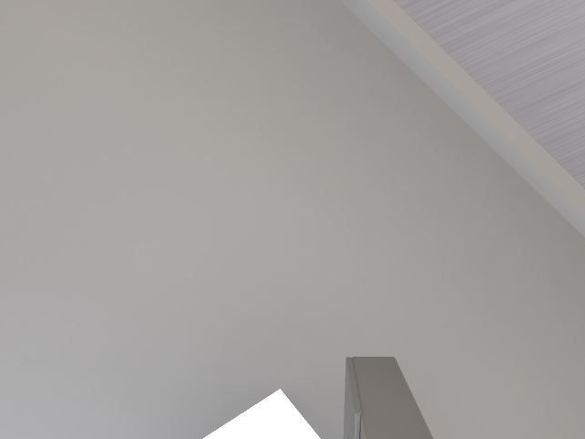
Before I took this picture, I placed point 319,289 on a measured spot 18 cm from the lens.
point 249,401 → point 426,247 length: 7 cm
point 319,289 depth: 18 cm
